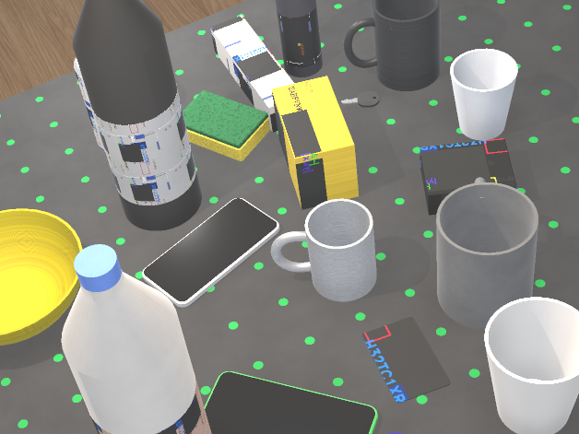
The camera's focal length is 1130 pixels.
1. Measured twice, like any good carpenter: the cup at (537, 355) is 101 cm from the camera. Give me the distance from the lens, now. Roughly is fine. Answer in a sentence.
The distance between the lens and the cup at (537, 355) is 101 cm.
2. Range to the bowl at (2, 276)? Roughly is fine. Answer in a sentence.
Along the camera's viewing axis, the bowl at (2, 276) is 118 cm out.
